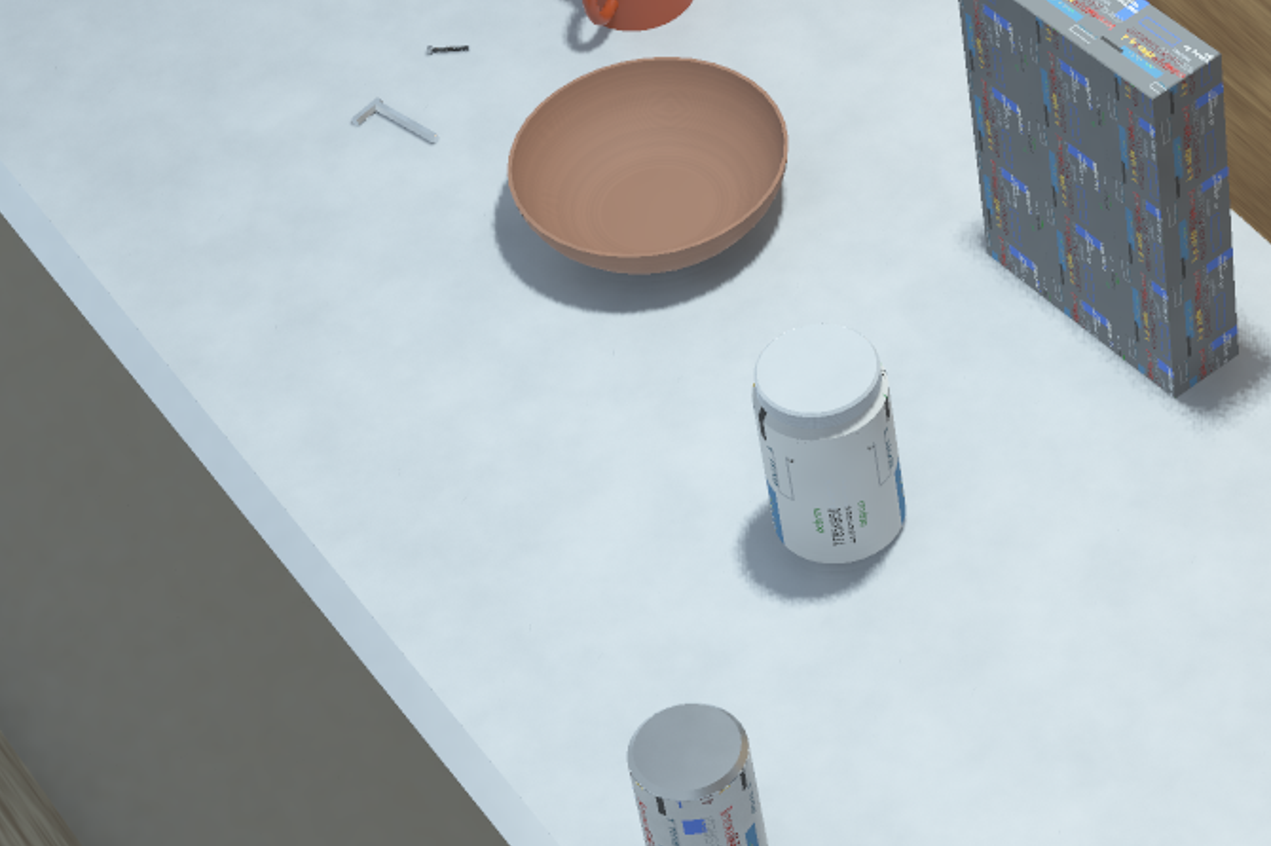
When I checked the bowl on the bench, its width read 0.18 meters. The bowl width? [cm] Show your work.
Physical span = 18.0 cm, as given
So the width is 18.0 cm.
